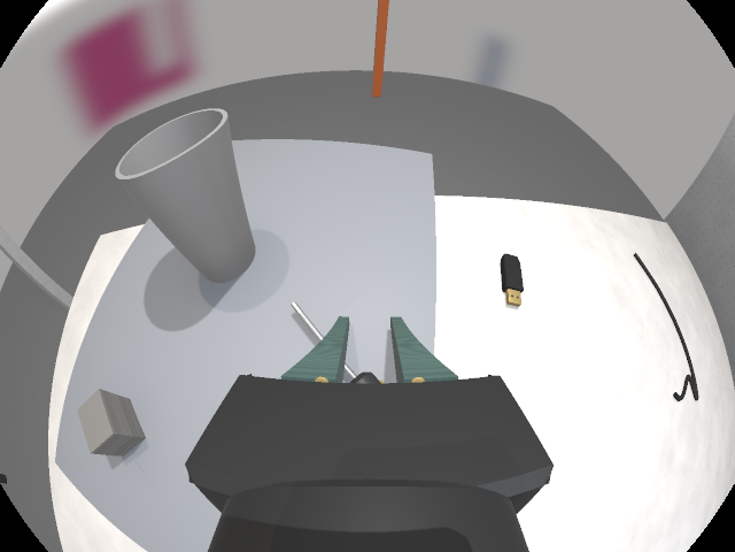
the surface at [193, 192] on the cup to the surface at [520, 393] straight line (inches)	9.1
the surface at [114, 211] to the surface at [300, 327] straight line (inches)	97.9
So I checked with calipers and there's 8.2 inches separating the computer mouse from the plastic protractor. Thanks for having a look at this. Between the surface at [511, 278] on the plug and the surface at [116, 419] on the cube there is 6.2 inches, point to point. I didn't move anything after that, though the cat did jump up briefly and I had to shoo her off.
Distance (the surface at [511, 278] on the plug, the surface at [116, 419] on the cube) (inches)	6.2
